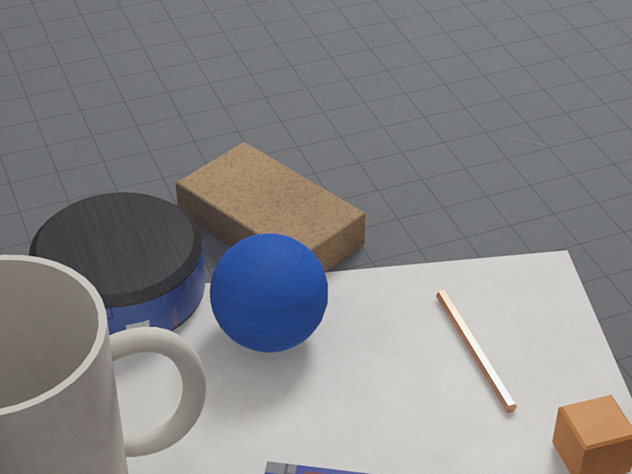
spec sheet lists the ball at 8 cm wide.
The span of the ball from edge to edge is 8 cm.
